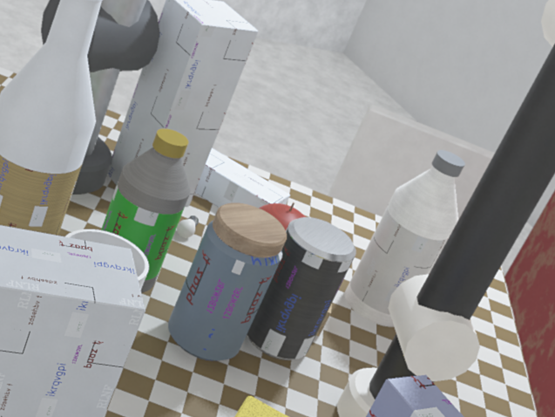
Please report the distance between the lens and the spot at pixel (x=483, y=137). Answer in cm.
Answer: I'd estimate 373.7cm.
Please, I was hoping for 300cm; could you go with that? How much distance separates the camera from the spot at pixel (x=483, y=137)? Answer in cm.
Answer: It's 373.7cm away.
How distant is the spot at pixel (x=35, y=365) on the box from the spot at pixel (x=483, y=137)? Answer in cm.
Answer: That's roughly 325.8cm.
